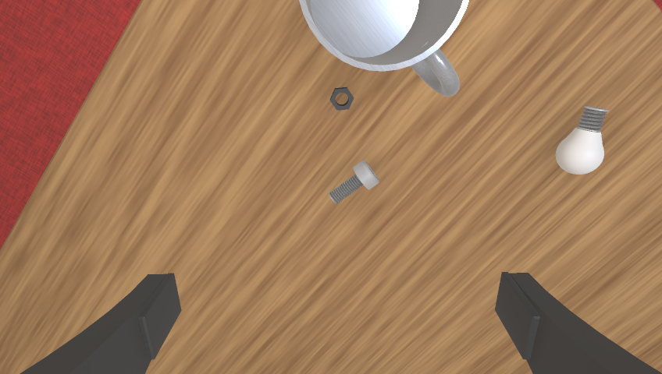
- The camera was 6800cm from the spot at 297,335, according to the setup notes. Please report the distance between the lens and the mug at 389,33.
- Approximately 28cm.
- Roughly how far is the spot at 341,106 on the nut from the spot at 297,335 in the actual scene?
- About 23.4cm apart.
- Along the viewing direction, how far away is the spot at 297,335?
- 6800cm can't be right. It looks like about 38.3cm.
